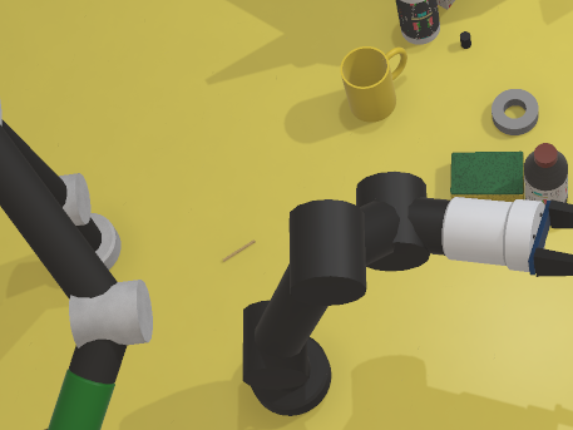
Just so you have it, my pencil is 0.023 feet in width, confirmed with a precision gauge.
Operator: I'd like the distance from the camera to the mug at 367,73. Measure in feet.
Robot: 6.6 feet.
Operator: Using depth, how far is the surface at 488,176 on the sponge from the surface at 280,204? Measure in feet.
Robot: 1 foot.
